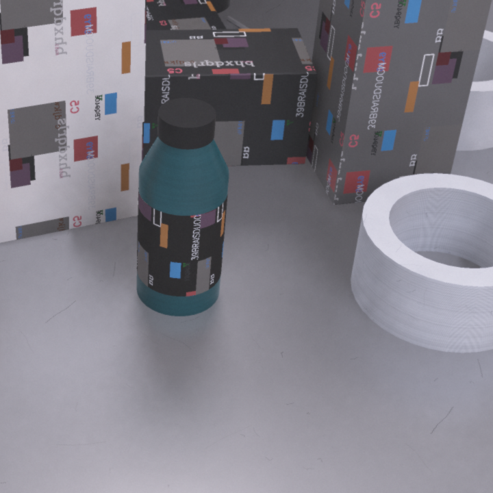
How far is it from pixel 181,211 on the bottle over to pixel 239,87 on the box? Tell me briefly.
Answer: Estimated: 6.3 inches.
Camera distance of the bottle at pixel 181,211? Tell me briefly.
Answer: It's 22 inches away.
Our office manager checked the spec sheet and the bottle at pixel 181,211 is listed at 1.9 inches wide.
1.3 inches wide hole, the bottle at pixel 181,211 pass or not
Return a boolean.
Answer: False
